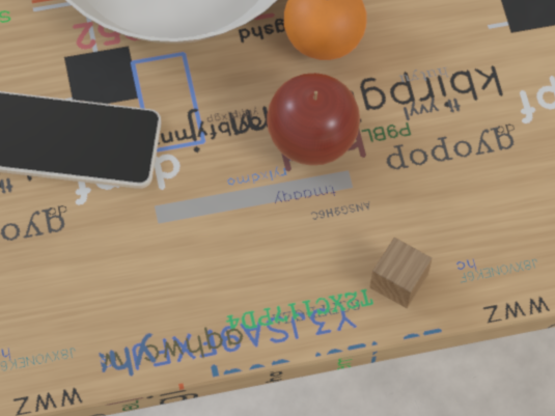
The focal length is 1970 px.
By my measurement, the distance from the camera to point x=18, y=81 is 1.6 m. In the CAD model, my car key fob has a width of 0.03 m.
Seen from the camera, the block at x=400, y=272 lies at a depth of 1.5 m.
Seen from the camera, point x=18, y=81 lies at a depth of 1.6 m.
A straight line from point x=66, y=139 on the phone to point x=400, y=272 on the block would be 0.29 m long.
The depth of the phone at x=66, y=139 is 1.57 m.
